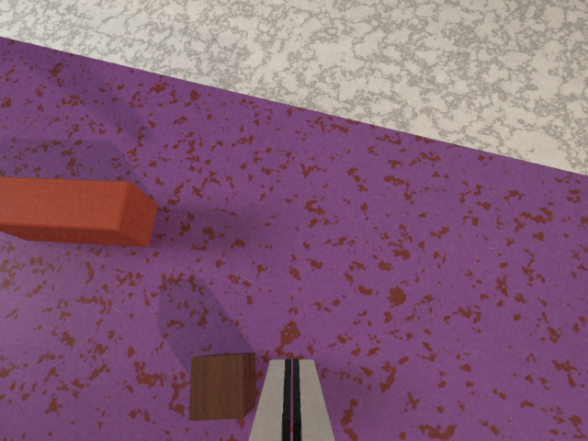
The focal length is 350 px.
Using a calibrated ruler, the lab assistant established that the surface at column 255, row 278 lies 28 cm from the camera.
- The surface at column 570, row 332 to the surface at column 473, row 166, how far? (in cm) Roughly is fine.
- around 14 cm
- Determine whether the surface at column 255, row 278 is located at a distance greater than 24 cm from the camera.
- yes
